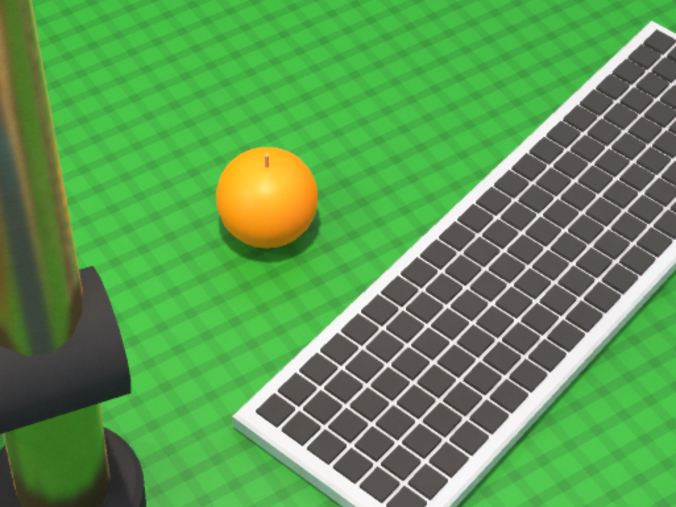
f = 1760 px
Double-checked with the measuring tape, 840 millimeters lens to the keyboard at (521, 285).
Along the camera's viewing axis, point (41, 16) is 968 millimeters out.
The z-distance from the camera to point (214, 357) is 824 millimeters.
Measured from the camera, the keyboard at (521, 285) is 840 millimeters away.
